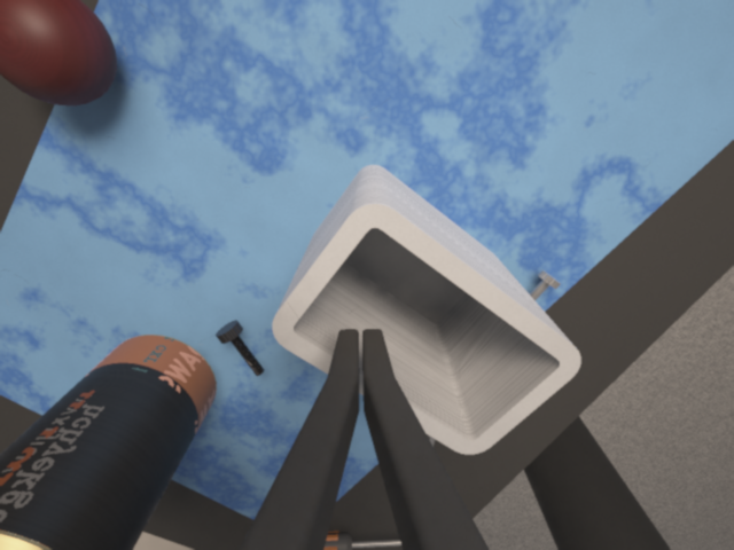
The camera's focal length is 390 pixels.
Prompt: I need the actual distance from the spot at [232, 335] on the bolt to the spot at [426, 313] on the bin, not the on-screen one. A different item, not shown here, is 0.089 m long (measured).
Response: 0.109 m

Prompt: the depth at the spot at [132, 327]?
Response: 0.228 m

